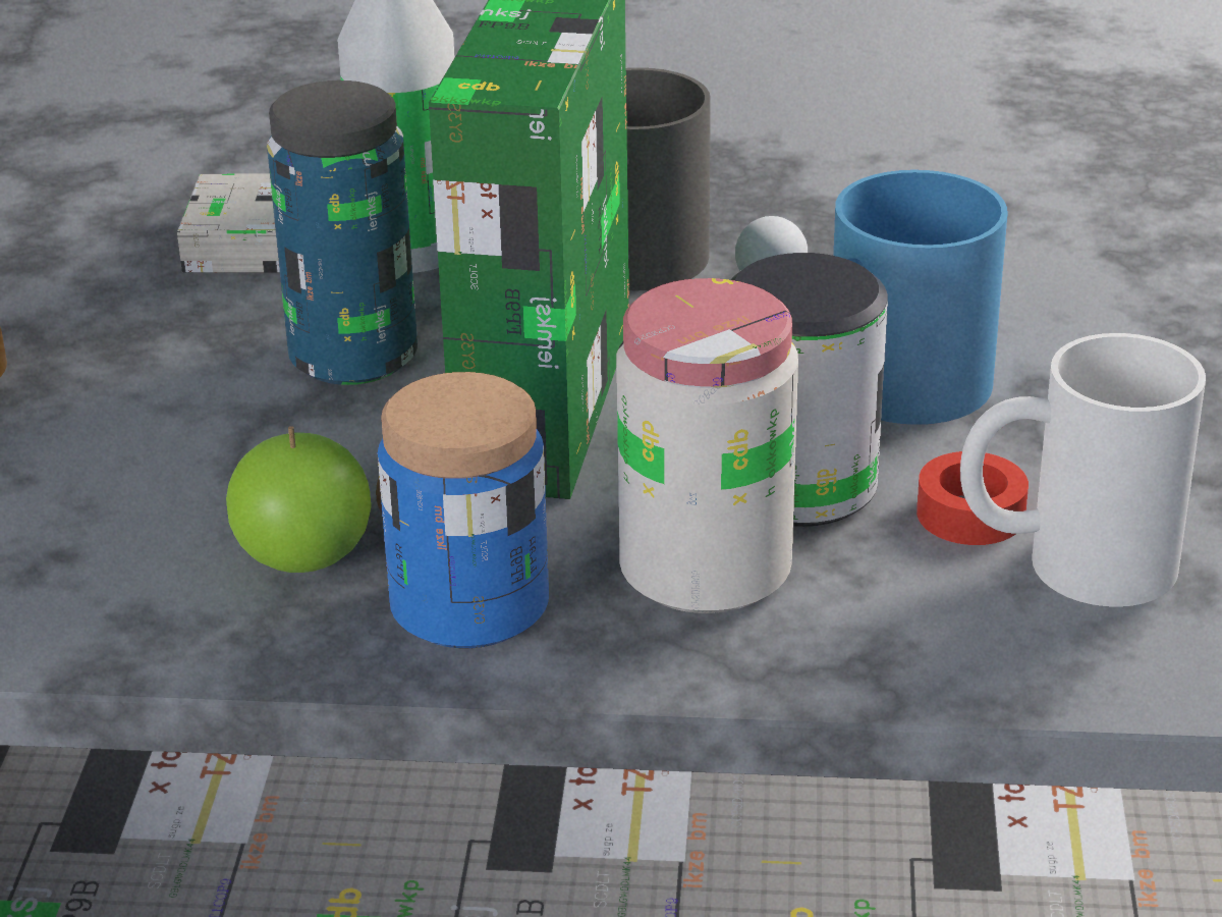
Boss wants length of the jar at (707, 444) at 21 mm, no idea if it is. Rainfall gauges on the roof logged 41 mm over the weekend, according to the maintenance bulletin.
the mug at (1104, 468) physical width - 99 mm
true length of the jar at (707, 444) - 147 mm
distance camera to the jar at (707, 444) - 1005 mm
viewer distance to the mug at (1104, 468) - 1023 mm
